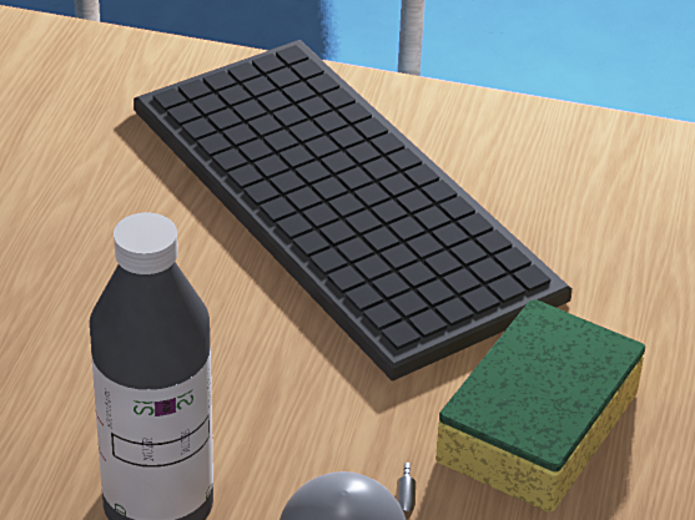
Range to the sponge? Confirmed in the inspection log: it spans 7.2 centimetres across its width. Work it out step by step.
Real size ≈ 7.2 cm (given)
Opposite edges: (480, 360), (599, 445)
Size in pixels = √((599 - 480)² + (445 - 360)²) = 146 px
Focal length ≈ 2020 px
Distance from the camera = focal length × real size / size in pixels = 2020 × 7.2 / 146 = 99.6 cm
